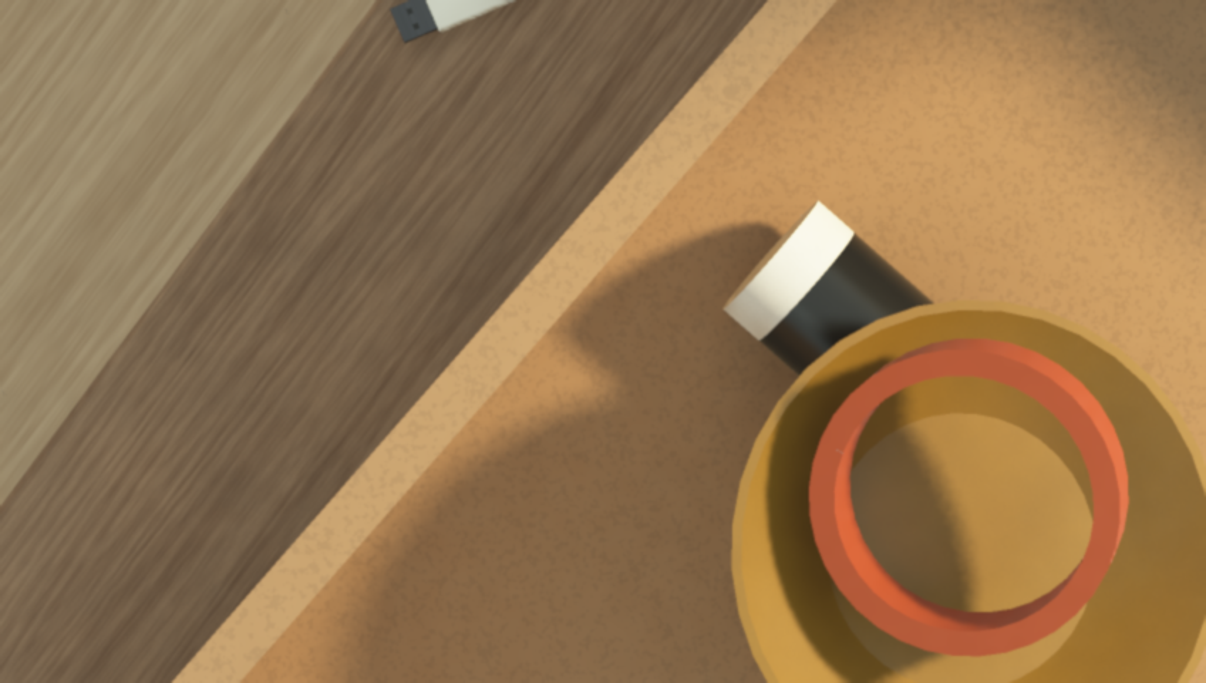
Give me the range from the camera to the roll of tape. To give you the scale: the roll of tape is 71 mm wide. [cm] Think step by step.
Physical span ≈ 7.1 cm (your figure)
Edges: (850, 601), (1091, 394)
Apparent span = √((1091 - 850)² + (601 - 394)²) = 318 px
Focal length ≈ 2760 px
Depth = focal length · physical span / apparent span = 2760 · 7.1 / 318 = 61.6 cm
